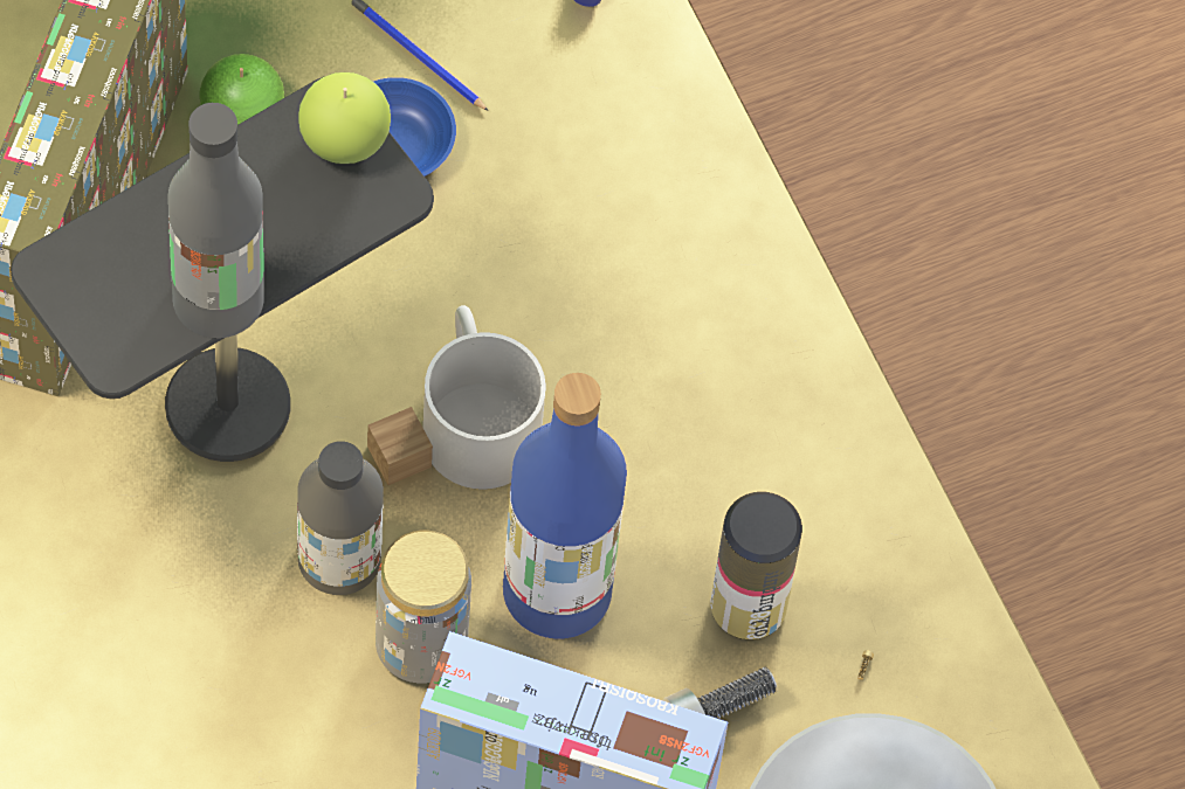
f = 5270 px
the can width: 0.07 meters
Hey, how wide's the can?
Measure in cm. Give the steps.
True size = 7.0 cm, as given
There's nothing to calculate: the width is 7.0 cm.
